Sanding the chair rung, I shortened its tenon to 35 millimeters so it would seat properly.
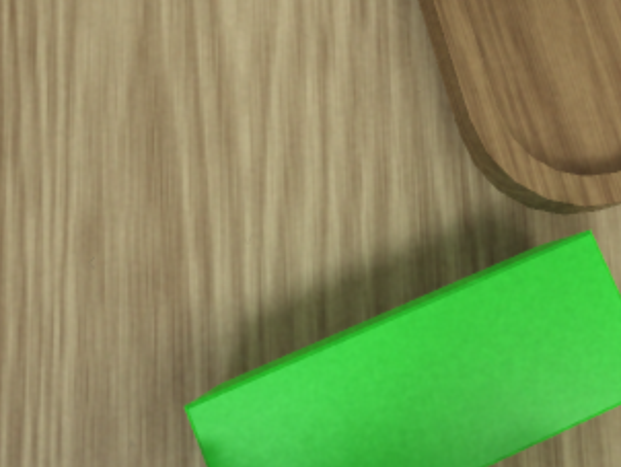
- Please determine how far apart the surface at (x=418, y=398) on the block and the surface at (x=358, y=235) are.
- approx. 60 millimeters
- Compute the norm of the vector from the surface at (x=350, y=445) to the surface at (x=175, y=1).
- approx. 134 millimeters
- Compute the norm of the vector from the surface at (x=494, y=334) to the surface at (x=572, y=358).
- approx. 18 millimeters
